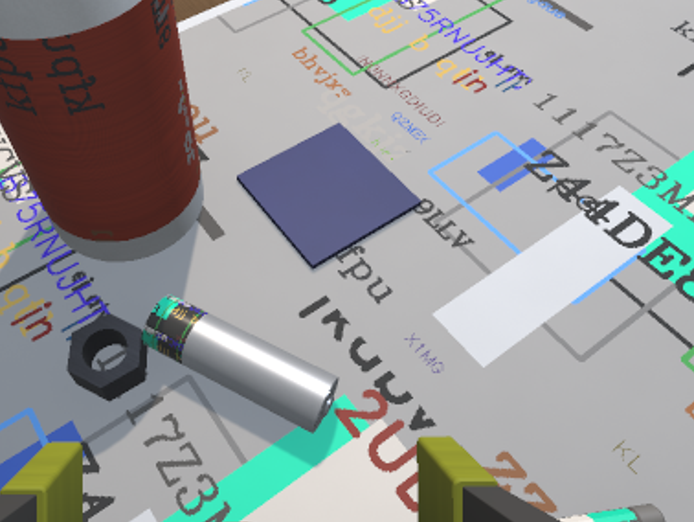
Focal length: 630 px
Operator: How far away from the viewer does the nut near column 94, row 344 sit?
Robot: 8.9 inches
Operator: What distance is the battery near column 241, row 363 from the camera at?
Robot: 8.4 inches
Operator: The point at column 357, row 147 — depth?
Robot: 11.6 inches
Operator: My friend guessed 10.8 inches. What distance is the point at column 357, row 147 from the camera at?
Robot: 11.6 inches
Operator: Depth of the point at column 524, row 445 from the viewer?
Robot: 9.1 inches
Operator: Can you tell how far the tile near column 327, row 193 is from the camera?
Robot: 11 inches
